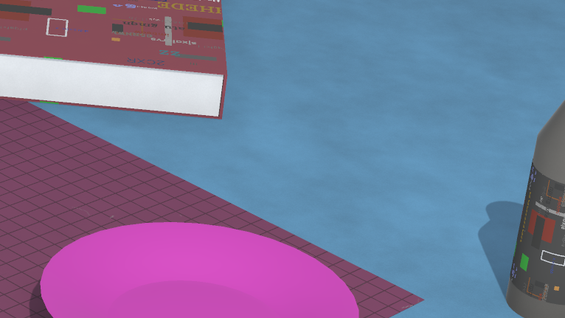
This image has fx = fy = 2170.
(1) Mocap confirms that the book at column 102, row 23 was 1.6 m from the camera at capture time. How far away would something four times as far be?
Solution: 6.4 m.
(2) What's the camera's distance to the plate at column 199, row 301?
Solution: Approximately 1.3 m.
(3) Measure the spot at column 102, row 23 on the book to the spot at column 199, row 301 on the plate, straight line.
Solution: Approximately 0.36 m.
